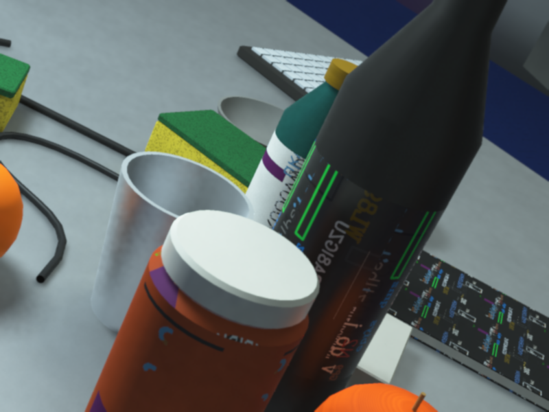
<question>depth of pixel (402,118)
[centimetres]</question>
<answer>Around 44.6 cm</answer>
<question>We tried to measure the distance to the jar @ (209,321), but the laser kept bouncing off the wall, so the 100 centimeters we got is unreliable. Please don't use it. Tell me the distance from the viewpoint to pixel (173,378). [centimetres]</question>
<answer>Around 39.4 cm</answer>
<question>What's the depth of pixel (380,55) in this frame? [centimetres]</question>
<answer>Around 46.3 cm</answer>
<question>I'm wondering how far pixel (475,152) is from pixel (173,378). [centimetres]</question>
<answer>Around 18.6 cm</answer>
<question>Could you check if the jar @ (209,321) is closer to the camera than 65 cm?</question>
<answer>Yes</answer>
